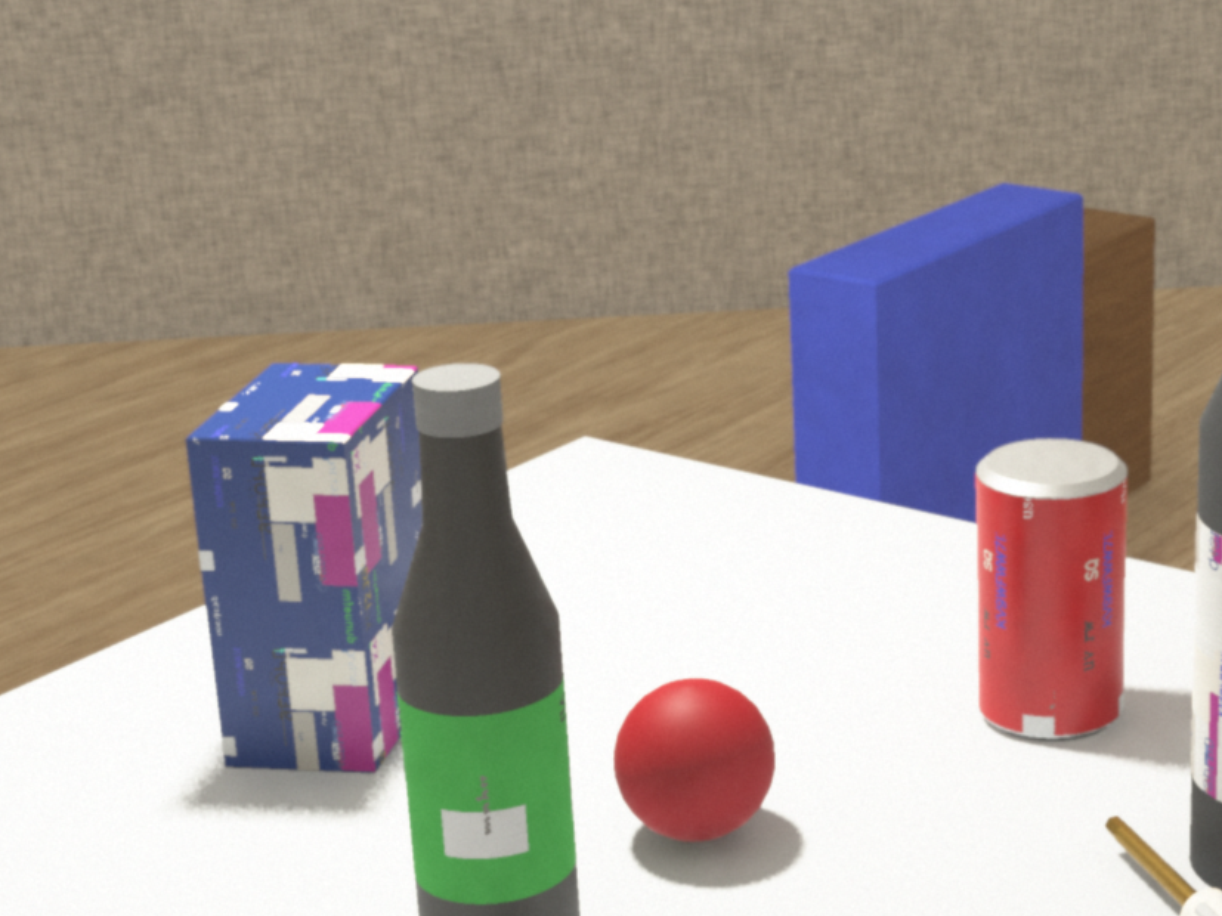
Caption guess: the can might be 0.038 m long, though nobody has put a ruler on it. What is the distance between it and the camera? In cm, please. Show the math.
Physical span ~ 13.3 cm
Endpoints: (1052, 439), (1052, 740)
Span in pixels = 740 - 439 = 301 px
Focal length ~ 2520 px
Distance = focal length * physical span / span in pixels = 2520 * 13.3 / 301 = 111.3 cm
